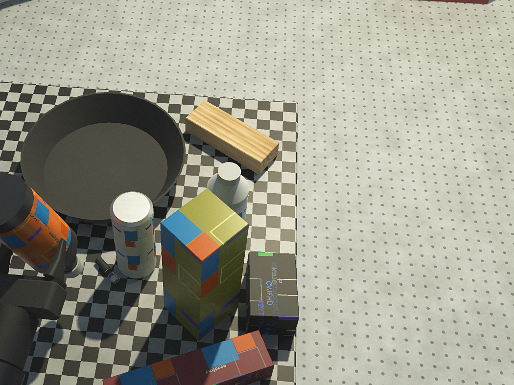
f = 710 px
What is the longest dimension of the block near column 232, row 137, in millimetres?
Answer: Probably 145 mm.
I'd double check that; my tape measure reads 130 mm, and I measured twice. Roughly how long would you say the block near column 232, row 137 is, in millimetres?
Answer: The stated value is 130 mm.
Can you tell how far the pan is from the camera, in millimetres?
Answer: It's 963 mm away.
